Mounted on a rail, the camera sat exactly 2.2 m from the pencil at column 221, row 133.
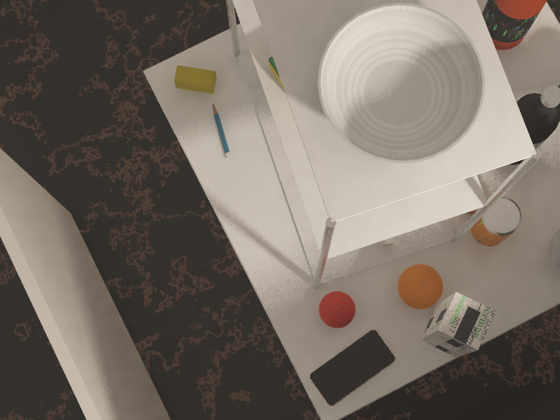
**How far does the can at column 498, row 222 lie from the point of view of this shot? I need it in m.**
About 2 m

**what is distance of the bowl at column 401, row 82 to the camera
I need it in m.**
About 1.5 m

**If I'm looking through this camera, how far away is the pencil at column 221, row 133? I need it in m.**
2.2 m

